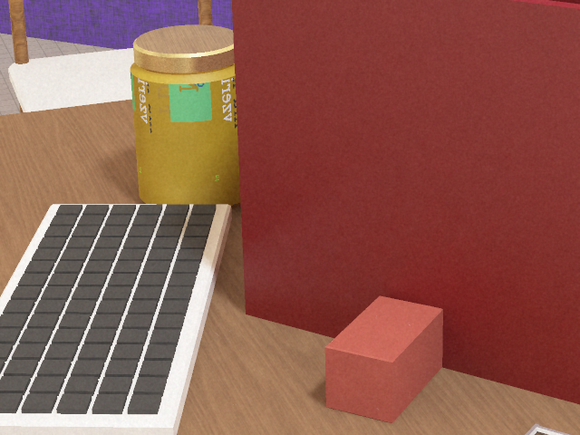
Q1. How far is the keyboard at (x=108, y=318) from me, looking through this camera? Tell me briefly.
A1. I'd estimate 88.2 cm.

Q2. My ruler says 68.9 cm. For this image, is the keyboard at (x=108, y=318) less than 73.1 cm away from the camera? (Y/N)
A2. Y

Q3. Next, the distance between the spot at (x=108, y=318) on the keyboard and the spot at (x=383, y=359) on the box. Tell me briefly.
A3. 14.6 cm

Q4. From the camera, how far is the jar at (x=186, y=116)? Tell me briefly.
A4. 80.4 cm from the camera.

